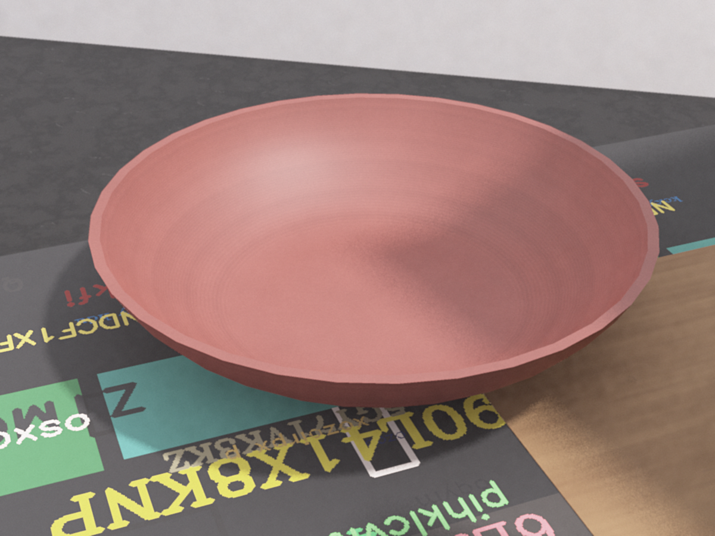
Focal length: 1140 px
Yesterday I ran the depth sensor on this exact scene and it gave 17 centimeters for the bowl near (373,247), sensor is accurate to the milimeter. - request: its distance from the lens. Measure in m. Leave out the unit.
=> 0.17
